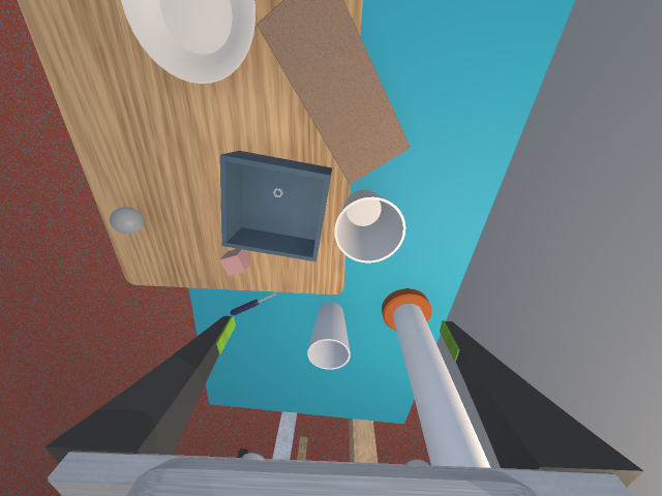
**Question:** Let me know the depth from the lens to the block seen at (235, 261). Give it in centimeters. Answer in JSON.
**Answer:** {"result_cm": 40.8}

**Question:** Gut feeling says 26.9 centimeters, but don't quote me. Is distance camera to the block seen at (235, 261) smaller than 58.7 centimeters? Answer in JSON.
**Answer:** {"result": true}

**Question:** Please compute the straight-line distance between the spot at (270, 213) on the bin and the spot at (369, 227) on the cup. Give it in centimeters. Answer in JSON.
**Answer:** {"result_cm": 16.1}

